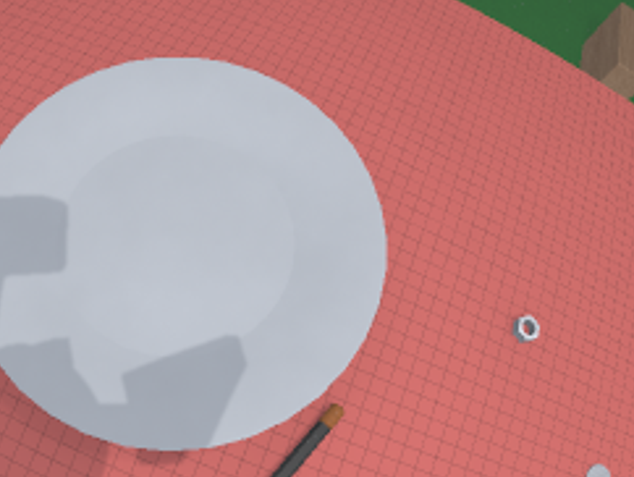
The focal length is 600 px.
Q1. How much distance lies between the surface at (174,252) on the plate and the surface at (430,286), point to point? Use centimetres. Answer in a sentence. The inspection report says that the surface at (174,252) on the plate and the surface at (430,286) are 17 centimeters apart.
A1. Between the surface at (174,252) on the plate and the surface at (430,286), the distance is 17 cm.

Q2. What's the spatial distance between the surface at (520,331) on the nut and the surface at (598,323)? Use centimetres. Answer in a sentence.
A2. A string stretched from the surface at (520,331) on the nut to the surface at (598,323) would measure 8.1 cm.

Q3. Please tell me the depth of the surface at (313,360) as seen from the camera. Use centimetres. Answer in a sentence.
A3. Measured from the camera, the surface at (313,360) is 33.9 cm away.

